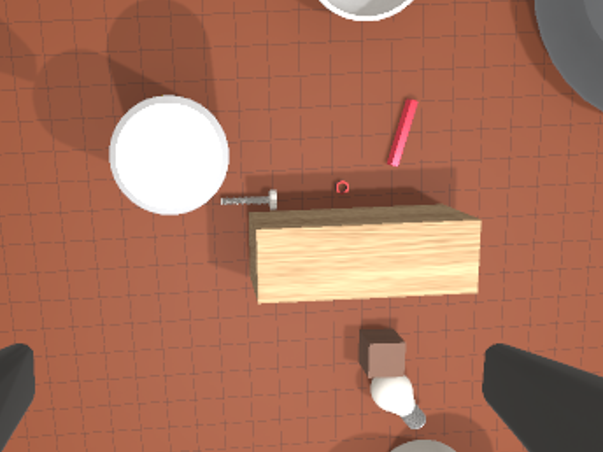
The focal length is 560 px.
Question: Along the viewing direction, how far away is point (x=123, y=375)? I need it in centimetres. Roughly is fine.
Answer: 45cm.

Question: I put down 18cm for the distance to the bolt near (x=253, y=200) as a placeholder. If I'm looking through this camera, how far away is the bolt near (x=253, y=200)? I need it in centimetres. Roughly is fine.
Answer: 43cm.

